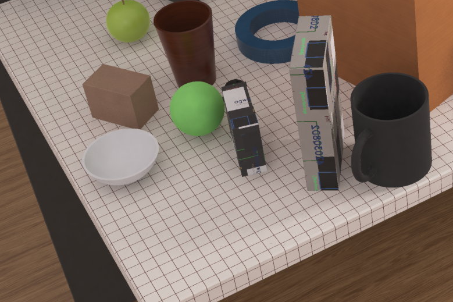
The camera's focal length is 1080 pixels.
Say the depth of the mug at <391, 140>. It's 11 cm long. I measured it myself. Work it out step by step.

Actual span = 11.0 cm (from the question)
Opposite edges: (391, 72), (391, 187)
Span in pixels = 187 − 72 = 115 px
Depth = focal length × actual span ÷ span in pixels = 1080 × 11.0 ÷ 115 = 103.3 cm
